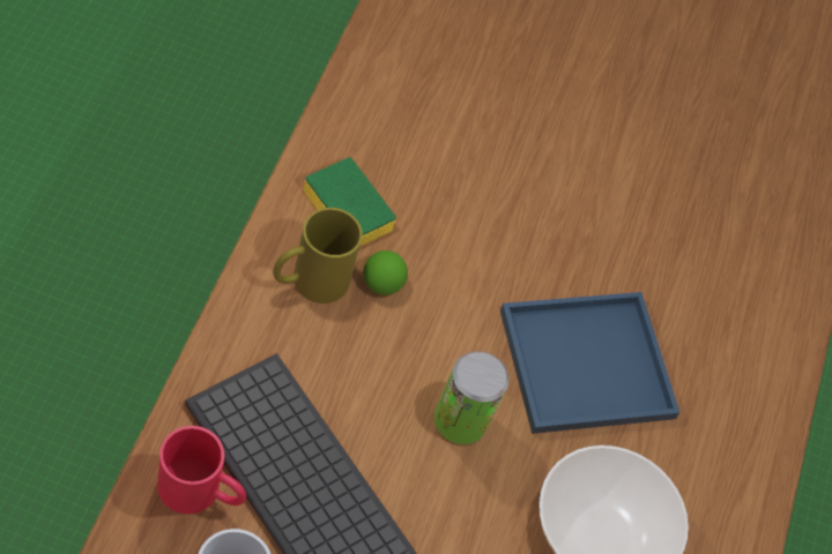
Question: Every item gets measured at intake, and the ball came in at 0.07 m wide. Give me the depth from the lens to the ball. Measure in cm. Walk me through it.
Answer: True size ≈ 7.0 cm (given)
Opposite edges: (363, 272), (407, 272)
Size in pixels = 407 − 363 = 44 px
Focal length ≈ 1510 px
Distance from the camera = focal length × true size / size in pixels = 1510 × 7.0 / 44 = 240.2 cm
